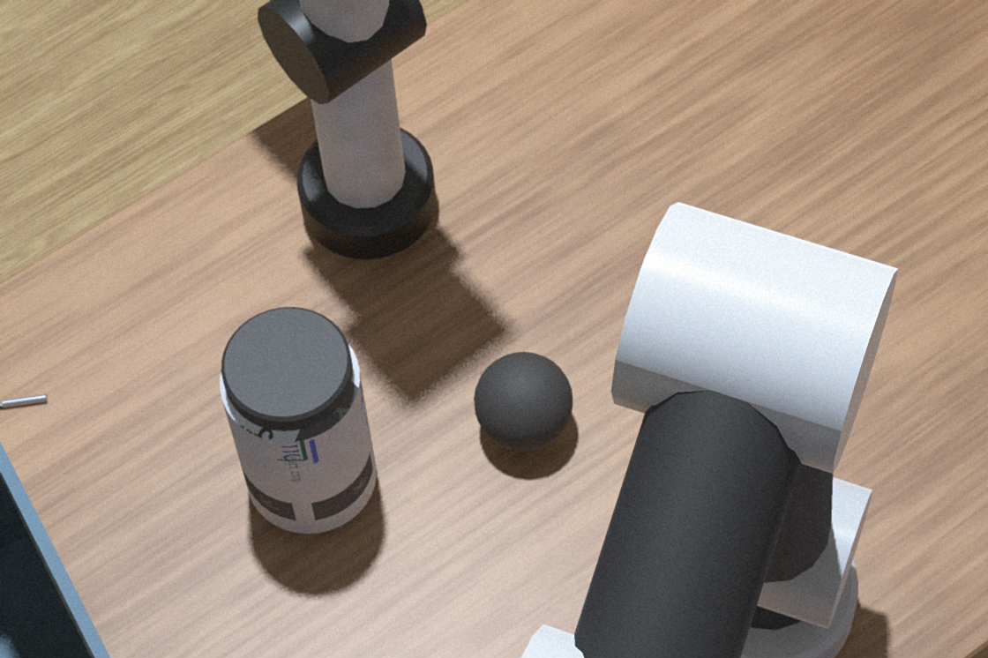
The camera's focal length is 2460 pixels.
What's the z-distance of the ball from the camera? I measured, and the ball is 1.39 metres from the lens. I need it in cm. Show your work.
Depth ≈ 139.0 cm (as stated)
There's nothing to calculate: the depth is 139.0 cm.
